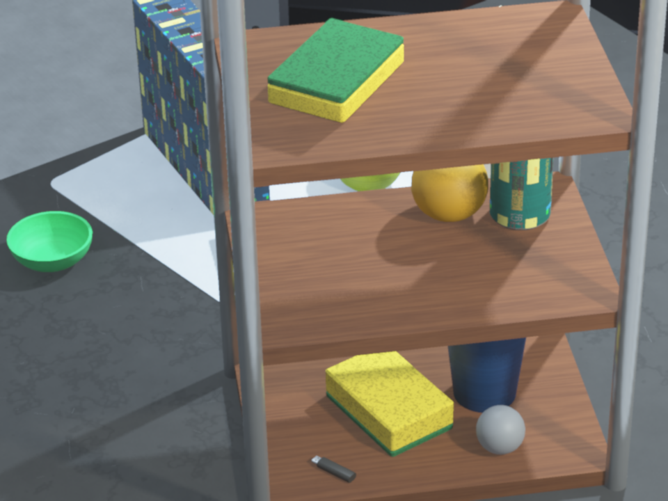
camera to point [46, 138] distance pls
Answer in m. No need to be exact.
I'd say 3.7 meters.
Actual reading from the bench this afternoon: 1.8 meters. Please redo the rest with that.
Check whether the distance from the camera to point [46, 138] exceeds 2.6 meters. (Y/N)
N
